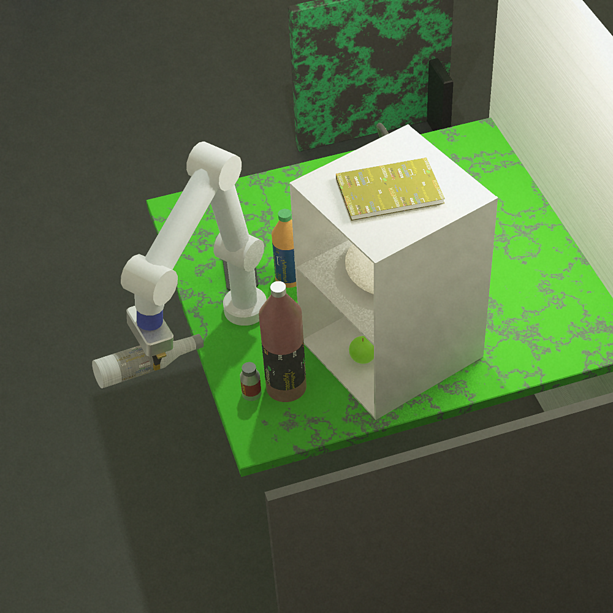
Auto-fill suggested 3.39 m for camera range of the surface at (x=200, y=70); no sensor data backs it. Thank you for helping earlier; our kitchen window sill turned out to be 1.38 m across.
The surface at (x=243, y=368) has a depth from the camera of 2.71 m.
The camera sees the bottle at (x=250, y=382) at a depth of 2.71 m.
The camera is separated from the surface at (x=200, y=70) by 4.69 m.
